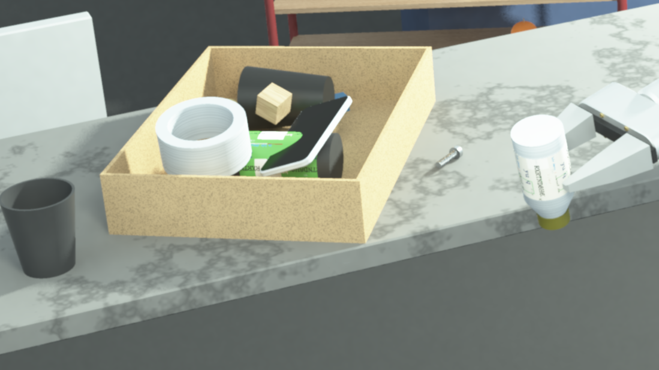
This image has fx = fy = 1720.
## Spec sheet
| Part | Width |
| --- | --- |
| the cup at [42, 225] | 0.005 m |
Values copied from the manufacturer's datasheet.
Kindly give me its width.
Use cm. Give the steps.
0.005 m can't be right, so I'll go by the picture.
Depth ≈ 185.9 cm
Edge pixels: (8, 228), (75, 227)
Size in the image = sqrt((75 - 8)^2 + (228 - 227)^2) = 67 px
Physical size = depth * size in the image / focal length = 185.9 * 67 / 1720 = 7.2 cm
